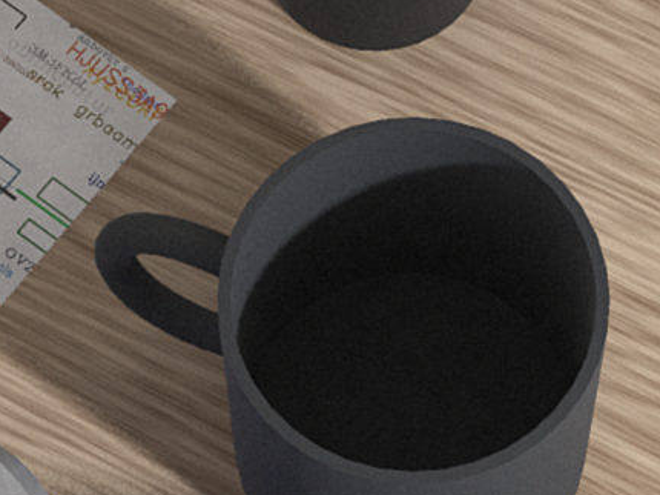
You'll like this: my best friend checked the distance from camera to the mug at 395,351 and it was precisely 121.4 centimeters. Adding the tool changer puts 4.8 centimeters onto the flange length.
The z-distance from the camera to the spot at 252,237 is 111 centimeters.
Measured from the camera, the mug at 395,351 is 121.4 centimeters away.
